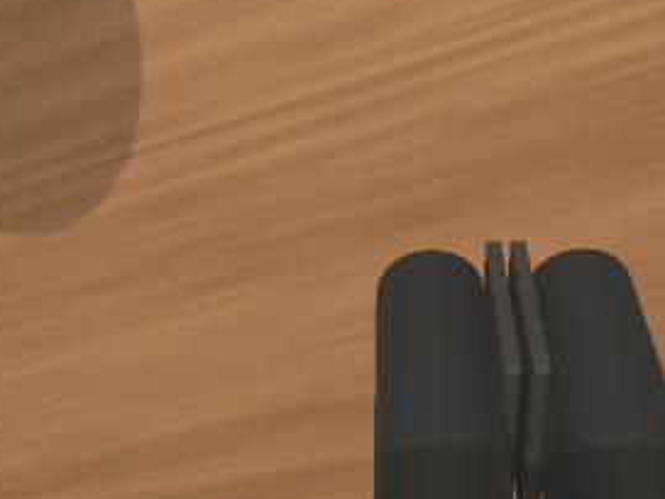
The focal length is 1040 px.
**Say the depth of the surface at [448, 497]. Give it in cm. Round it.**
Looks like 7 cm.

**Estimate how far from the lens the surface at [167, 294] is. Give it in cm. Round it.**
About 19 cm from the camera.

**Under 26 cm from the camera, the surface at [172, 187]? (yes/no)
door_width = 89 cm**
yes

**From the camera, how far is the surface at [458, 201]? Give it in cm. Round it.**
Approximately 17 cm.

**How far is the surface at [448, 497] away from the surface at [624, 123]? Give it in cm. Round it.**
That's roughly 10 cm.

